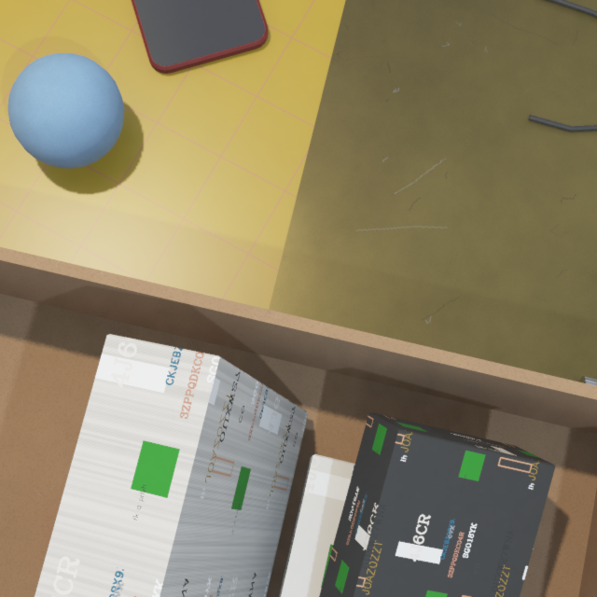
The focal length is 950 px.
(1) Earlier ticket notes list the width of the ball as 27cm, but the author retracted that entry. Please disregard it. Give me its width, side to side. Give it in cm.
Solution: 6.4
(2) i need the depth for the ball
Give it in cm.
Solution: 52.5
